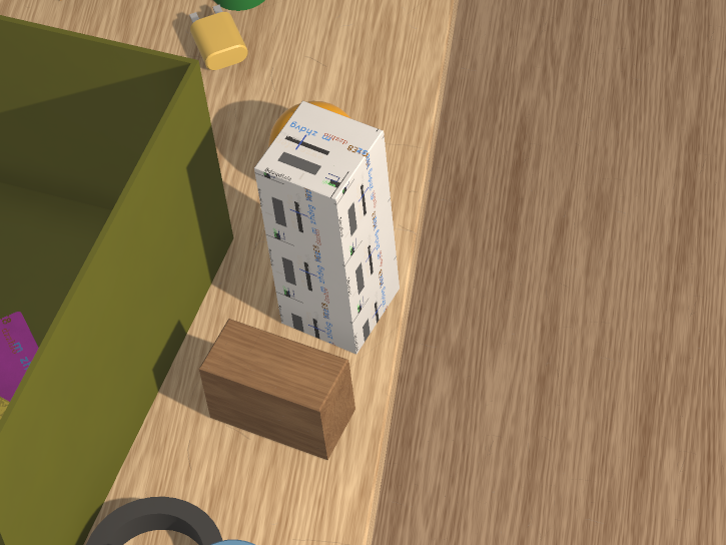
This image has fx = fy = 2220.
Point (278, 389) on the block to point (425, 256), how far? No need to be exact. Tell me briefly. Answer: Around 1 m, point to point.
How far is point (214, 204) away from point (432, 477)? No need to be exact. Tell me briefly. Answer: Close to 0.8 m.
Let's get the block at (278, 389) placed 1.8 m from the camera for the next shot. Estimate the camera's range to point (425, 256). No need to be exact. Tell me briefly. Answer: About 2.7 m.
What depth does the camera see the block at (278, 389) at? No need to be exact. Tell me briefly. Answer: 1.7 m, roughly.
